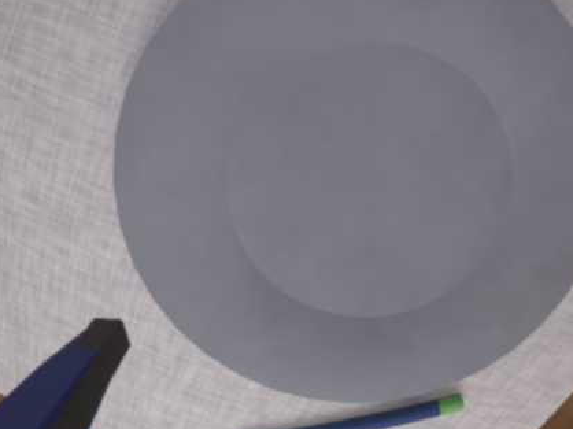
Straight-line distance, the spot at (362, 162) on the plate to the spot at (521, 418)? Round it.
0.19 metres
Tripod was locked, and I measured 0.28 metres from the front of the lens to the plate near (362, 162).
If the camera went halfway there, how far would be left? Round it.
0.14 metres
